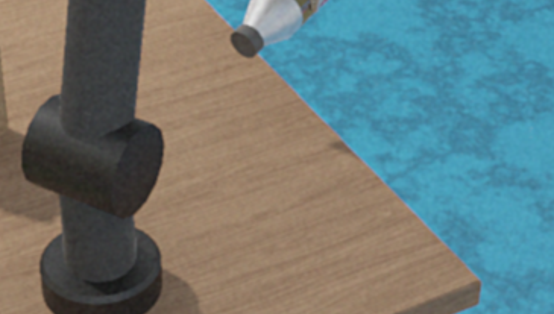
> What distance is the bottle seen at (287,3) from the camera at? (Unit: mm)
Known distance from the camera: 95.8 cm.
958 mm.
